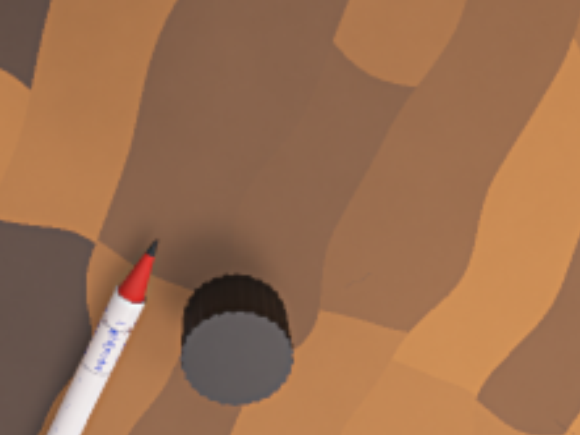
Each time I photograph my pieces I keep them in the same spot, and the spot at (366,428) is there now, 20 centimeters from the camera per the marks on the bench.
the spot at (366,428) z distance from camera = 20 centimeters
